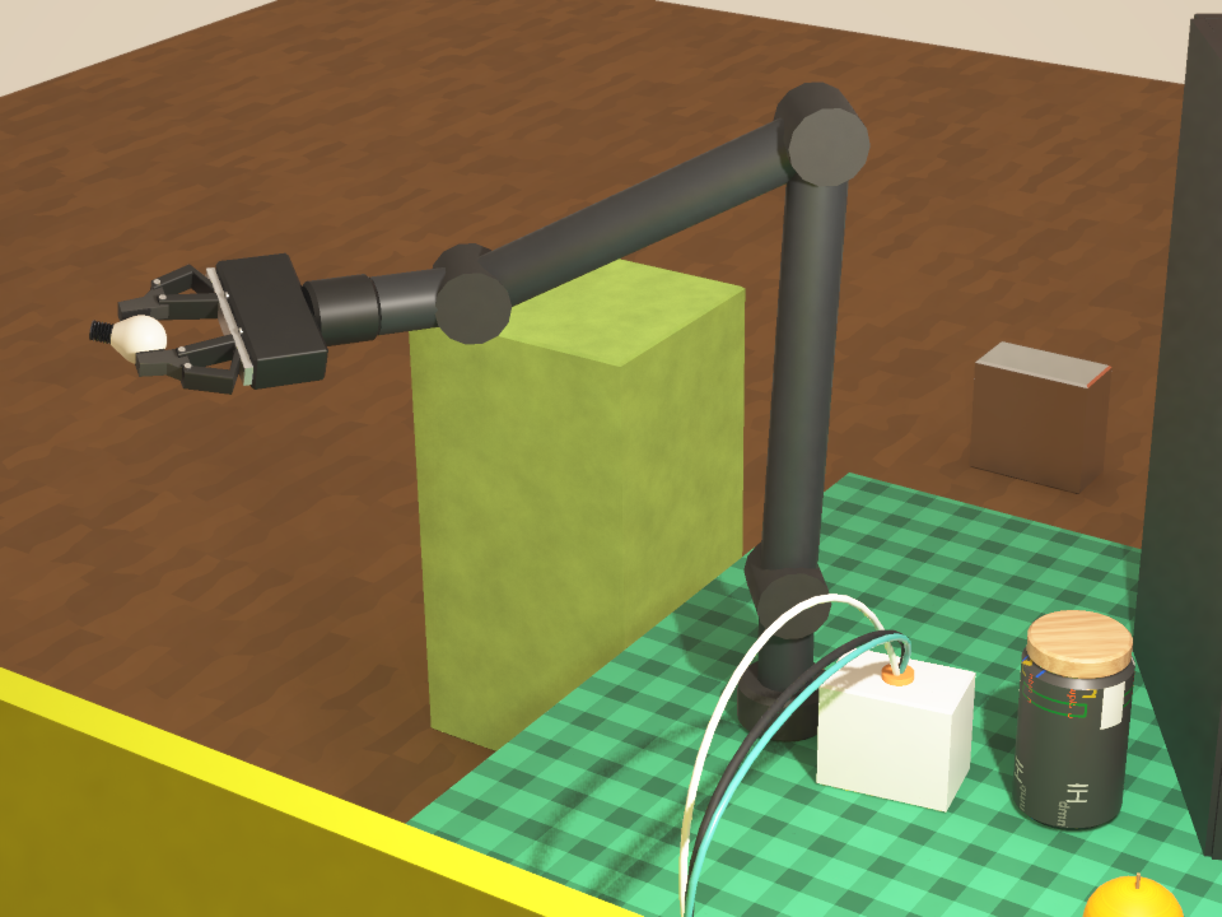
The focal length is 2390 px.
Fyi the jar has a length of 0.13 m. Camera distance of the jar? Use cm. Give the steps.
Actual span ≈ 13.0 cm (from the question)
Edges: (1066, 829), (1082, 610)
Span in pixels = √((1082 - 1066)² + (829 - 610)²) = 220 px
Depth = focal length · actual span / span in pixels = 2390 · 13.0 / 220 = 141.2 cm
